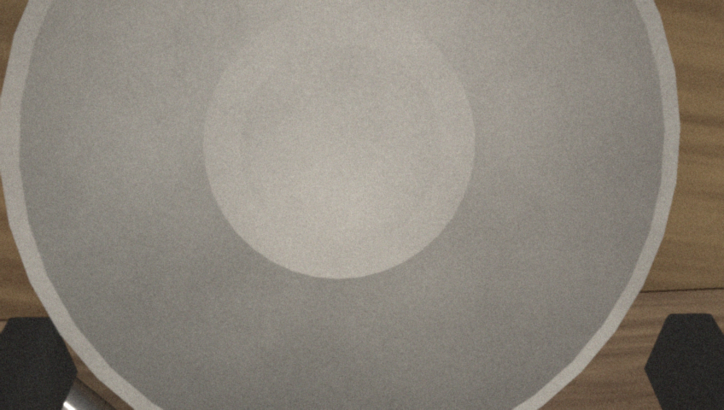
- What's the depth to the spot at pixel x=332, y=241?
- 14.5 cm
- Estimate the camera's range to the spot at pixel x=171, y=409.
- 11.3 cm
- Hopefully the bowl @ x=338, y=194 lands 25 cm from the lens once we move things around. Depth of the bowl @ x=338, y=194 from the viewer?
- 14.3 cm
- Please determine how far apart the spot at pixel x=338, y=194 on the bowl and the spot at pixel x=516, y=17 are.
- 5.4 cm
